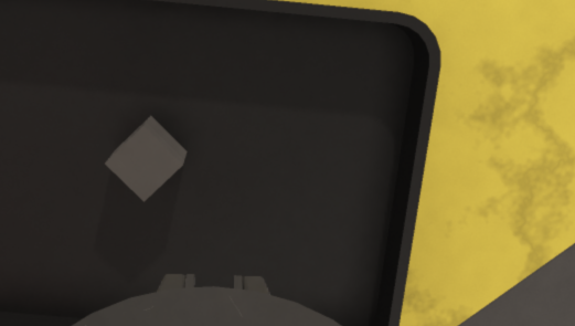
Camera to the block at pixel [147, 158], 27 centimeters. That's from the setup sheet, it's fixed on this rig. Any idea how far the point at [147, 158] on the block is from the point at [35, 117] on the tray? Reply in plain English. A string stretched from the point at [147, 158] on the block to the point at [35, 117] on the tray would measure 6.4 centimeters.
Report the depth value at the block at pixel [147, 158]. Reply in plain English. Along the camera's viewing axis, the block at pixel [147, 158] is 27 centimeters out.
